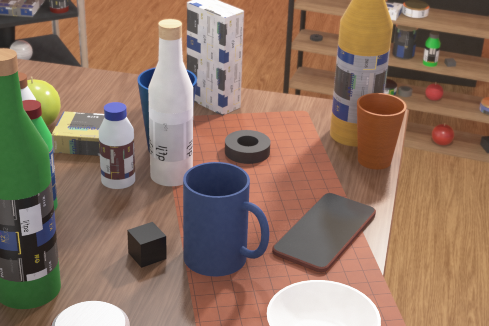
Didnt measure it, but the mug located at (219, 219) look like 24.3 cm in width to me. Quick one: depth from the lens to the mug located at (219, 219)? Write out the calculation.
Real size ≈ 10.2 cm
Edges: (183, 219), (266, 219)
Size in pixels = 266 - 183 = 83 px
Focal length ≈ 920 px
Distance from the camera = focal length * real size / size in pixels = 920 * 10.2 / 83 = 113.1 cm
